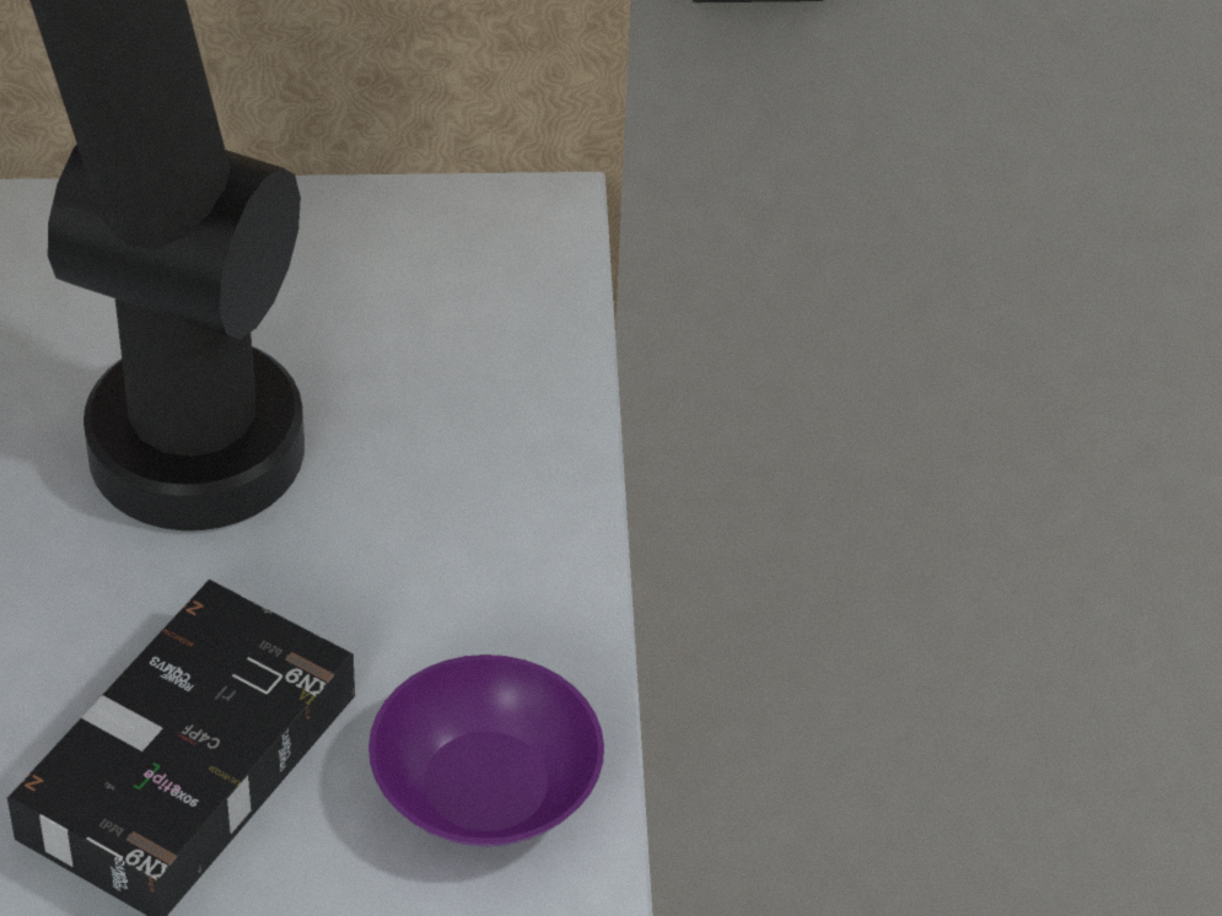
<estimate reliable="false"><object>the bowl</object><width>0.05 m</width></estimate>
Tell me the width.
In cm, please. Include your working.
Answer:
Distance ≈ 150.2 cm
Edge pixels: (369, 750), (603, 750)
Span in the image = 603 - 369 = 234 px
Focal length ≈ 3190 px
Real span = distance * span in the image / focal length = 150.2 * 234 / 3190 = 11.0 cm
